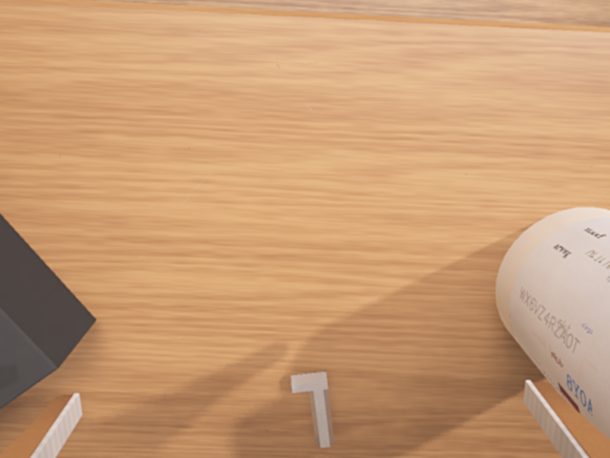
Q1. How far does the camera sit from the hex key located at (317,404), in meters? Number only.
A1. 0.223

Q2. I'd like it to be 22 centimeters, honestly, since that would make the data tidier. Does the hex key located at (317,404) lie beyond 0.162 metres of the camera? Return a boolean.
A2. true

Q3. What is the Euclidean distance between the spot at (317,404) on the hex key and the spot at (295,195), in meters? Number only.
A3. 0.087

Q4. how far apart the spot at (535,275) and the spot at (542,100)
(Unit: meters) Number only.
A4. 0.064

